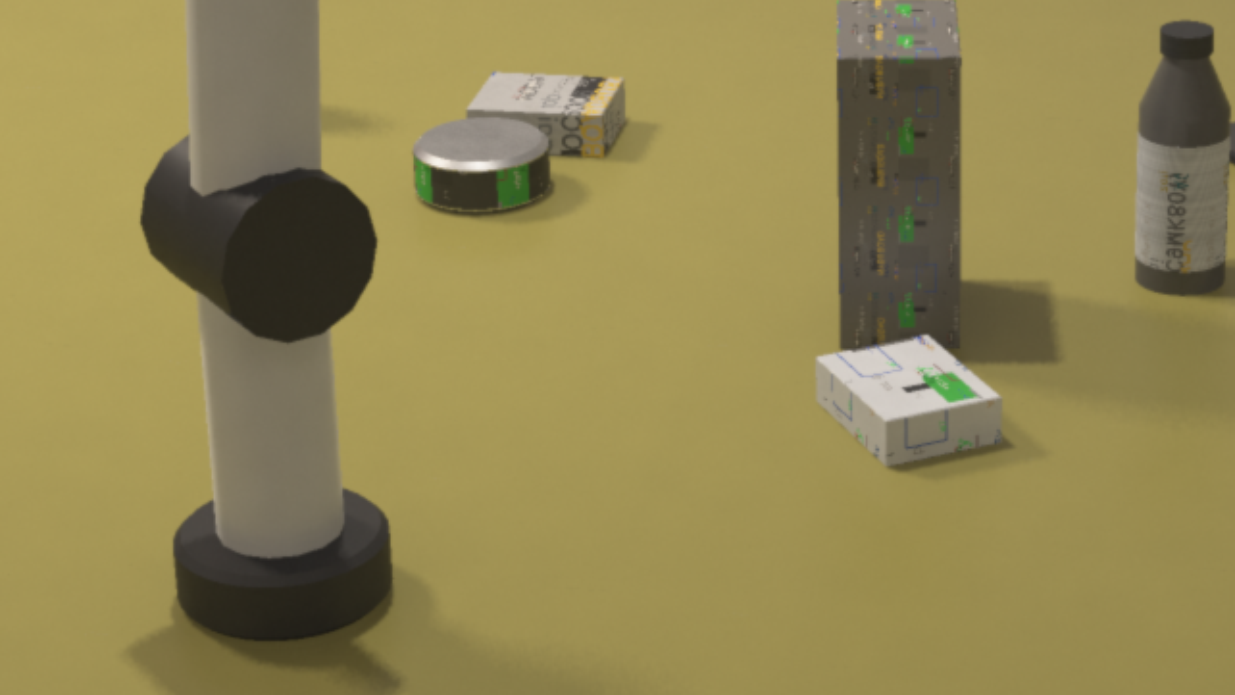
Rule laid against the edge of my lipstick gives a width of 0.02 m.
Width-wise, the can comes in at 0.08 m.
